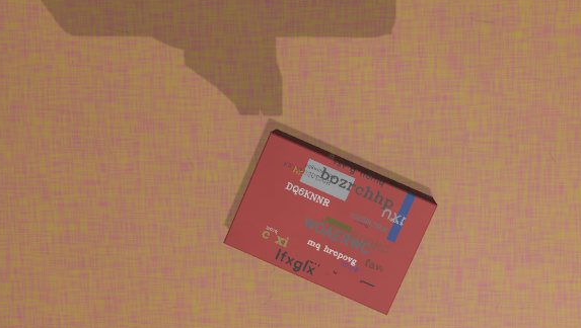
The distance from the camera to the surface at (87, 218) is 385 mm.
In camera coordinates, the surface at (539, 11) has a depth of 341 mm.
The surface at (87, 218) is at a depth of 385 mm.
